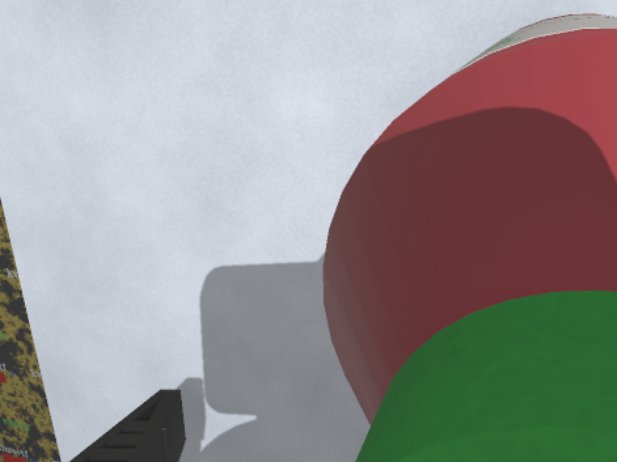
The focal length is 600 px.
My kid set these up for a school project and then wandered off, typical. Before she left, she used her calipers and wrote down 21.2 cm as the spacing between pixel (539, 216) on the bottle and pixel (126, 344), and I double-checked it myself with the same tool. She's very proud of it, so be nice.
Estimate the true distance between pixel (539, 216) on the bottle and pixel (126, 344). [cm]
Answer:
I get 21.2 cm.
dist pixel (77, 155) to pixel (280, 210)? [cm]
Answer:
It comes to 7.8 cm.
